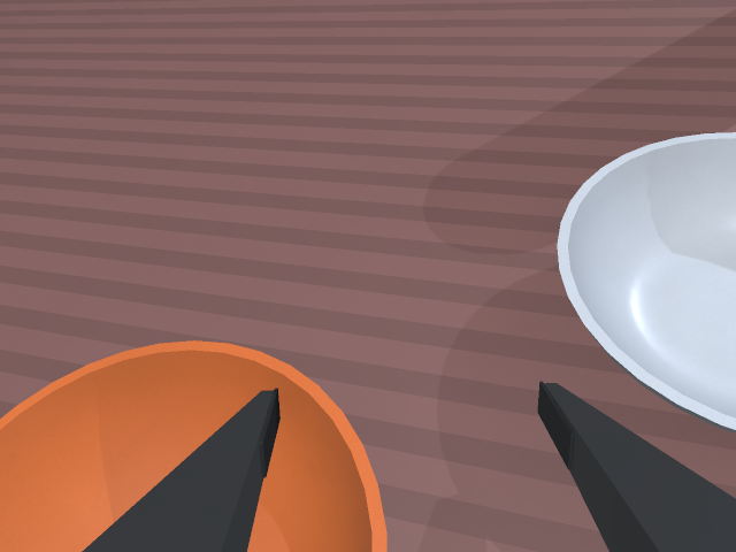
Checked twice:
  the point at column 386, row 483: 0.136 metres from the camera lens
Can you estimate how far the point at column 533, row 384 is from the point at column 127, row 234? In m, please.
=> The direct distance between the point at column 127, row 234 and the point at column 533, row 384 works out to 0.144 metres.
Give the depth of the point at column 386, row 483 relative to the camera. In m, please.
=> The z-distance from the camera to the point at column 386, row 483 is 0.136 metres.
